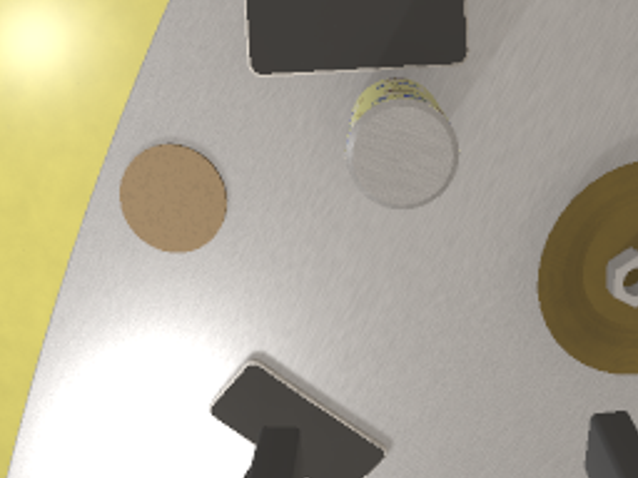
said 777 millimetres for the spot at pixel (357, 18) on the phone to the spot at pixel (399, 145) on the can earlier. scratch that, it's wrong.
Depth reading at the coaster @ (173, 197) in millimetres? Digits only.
555
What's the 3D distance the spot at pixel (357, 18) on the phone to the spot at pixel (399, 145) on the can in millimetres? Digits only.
136
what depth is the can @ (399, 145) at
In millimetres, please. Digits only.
411
